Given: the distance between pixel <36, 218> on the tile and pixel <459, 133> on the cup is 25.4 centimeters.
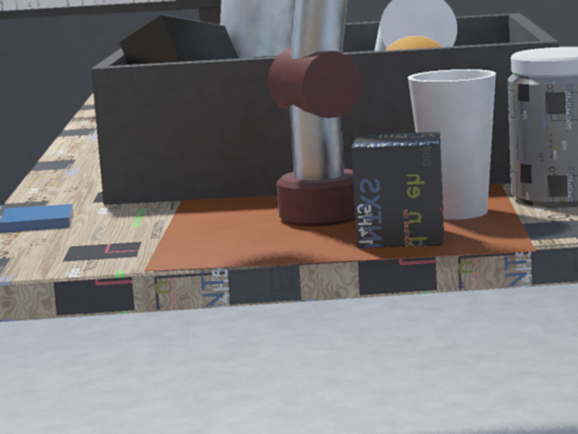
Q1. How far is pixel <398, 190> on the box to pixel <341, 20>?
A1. 11.6 centimeters

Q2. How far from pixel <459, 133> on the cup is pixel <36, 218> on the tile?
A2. Straight line: 25.4 centimeters.

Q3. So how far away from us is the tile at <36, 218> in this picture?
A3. The camera is 87.7 centimeters from the tile at <36, 218>.

